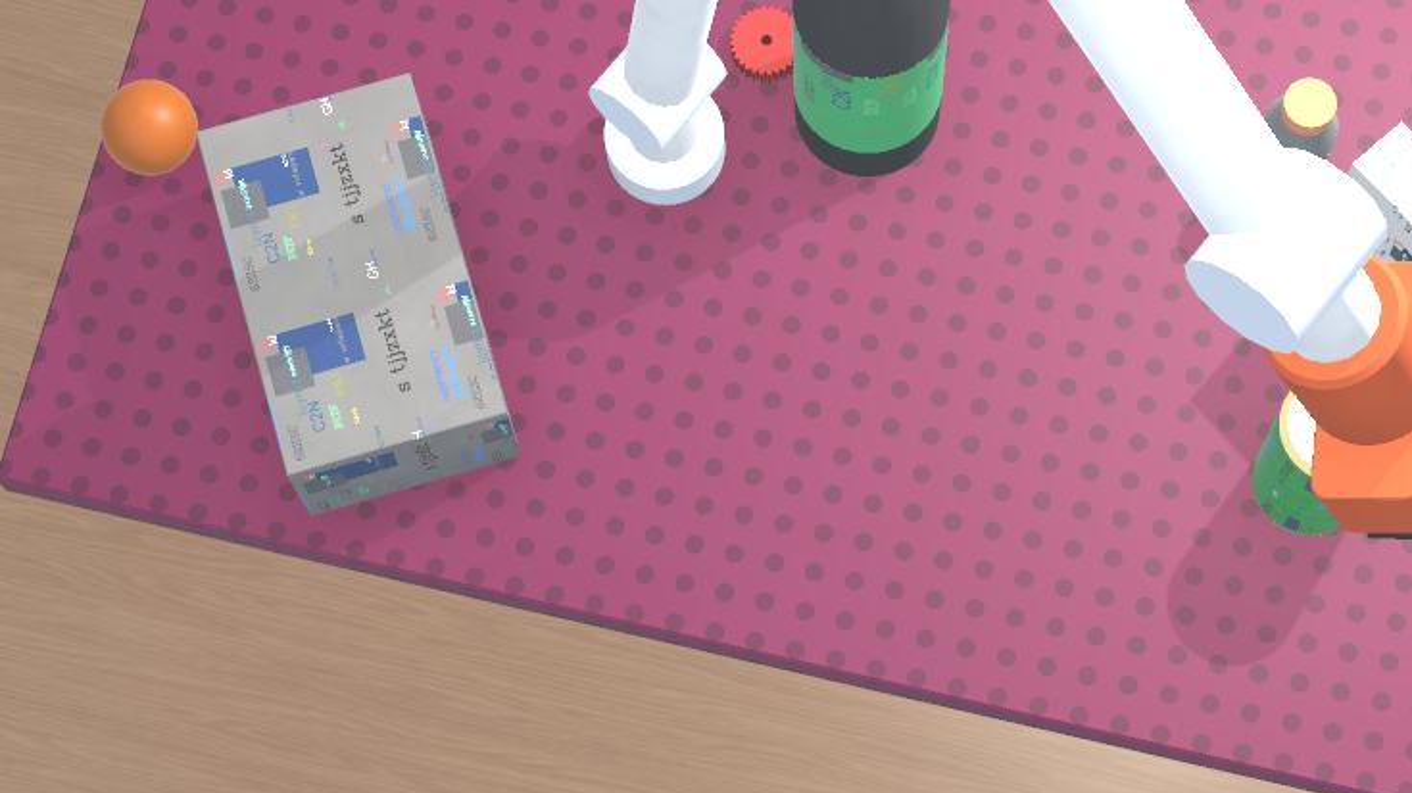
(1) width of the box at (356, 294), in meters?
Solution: 0.13 m
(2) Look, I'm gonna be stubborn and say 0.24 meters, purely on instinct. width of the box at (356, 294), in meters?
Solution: 0.13 m
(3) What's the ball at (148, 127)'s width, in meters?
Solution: 0.06 m
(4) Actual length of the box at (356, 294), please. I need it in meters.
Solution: 0.23 m
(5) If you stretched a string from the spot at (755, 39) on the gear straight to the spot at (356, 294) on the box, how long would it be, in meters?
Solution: 0.3 m
